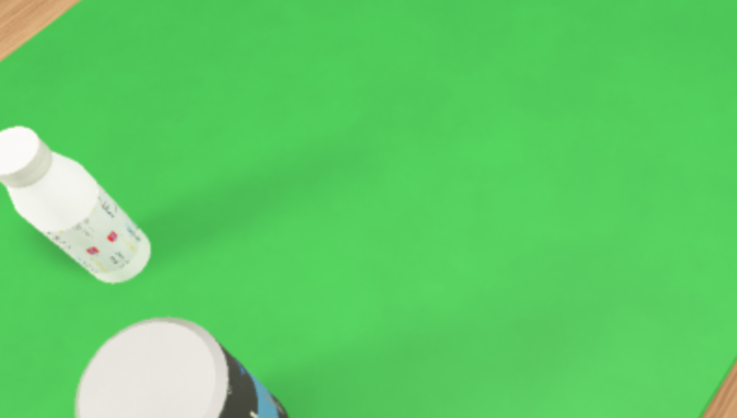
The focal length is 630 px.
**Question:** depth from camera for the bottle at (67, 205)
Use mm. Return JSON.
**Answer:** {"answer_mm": 365}

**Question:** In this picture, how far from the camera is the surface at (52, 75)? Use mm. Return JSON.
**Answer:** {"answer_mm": 547}

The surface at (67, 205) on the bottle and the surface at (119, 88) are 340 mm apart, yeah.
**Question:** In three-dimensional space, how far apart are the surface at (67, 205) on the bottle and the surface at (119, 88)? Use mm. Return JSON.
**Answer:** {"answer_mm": 340}

